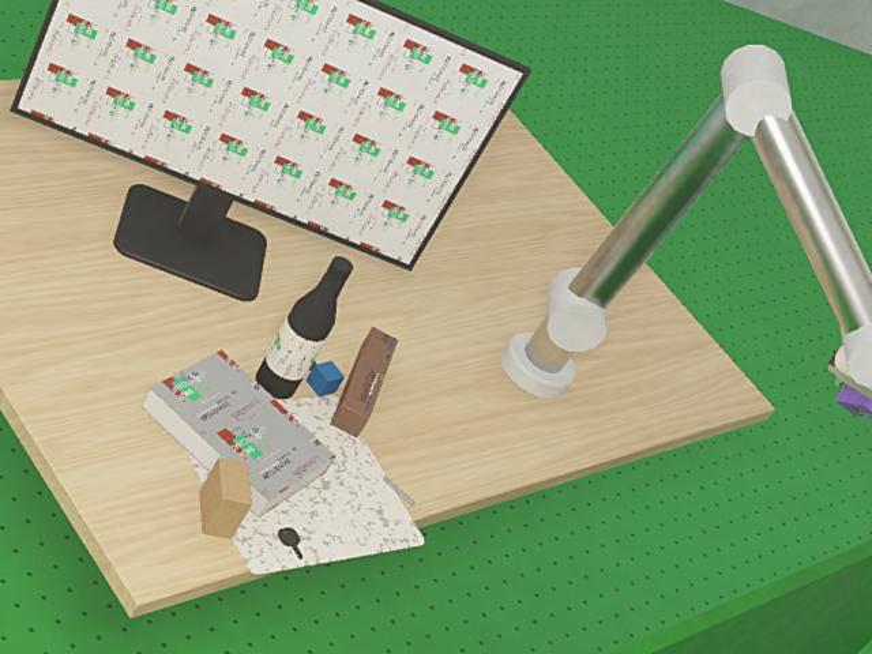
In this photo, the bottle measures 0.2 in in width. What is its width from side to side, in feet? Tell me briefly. Roughly 0.2 ft. The 0.2 in figure must have the wrong number or unit.
